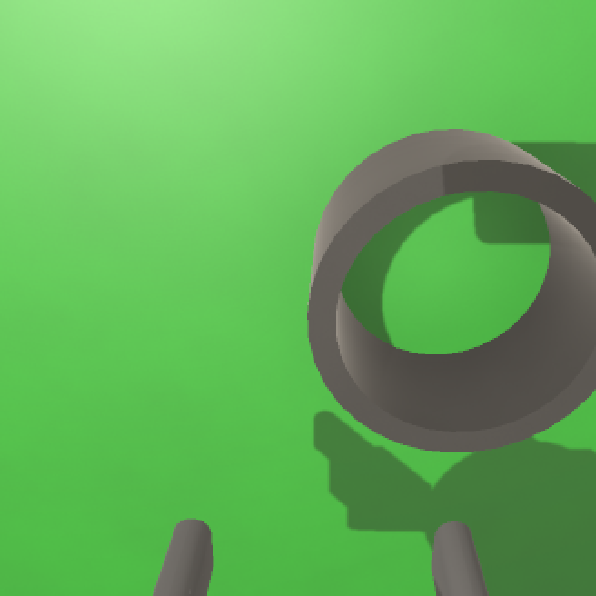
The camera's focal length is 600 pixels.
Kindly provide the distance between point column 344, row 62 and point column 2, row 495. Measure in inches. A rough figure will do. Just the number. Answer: 9
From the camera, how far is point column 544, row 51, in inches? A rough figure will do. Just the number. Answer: 7
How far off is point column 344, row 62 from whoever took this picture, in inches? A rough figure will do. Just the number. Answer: 7
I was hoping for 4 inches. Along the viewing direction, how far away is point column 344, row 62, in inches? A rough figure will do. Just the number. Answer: 7
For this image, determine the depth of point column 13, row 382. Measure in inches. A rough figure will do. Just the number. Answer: 10
